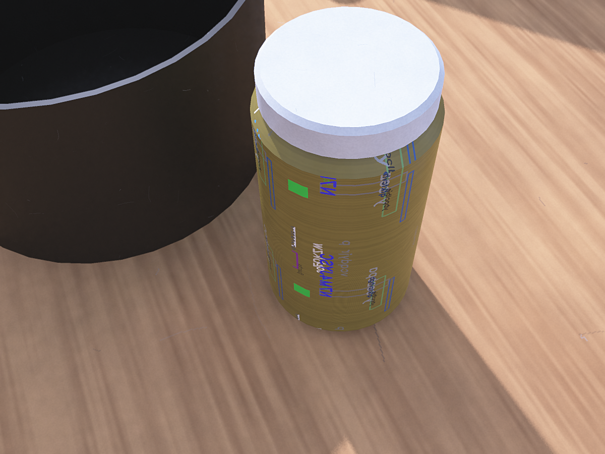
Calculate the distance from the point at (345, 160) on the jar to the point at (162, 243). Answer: Just about 15.9 cm.
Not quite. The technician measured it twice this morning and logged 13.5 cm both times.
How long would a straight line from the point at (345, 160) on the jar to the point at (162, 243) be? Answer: 13.5 cm
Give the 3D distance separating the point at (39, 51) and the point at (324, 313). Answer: It comes to 24 cm.
